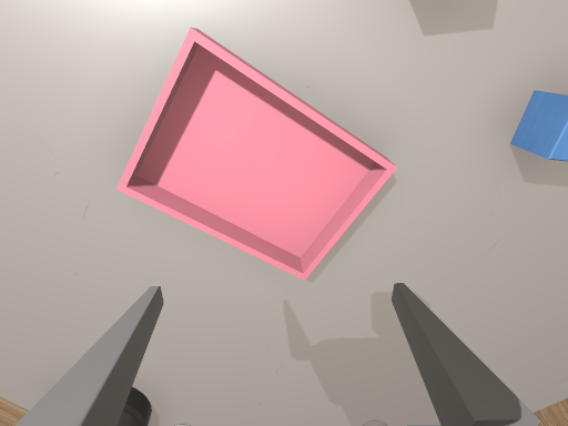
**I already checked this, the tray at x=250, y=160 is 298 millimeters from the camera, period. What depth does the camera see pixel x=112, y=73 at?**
262 millimeters

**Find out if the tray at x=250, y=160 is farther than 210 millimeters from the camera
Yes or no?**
yes

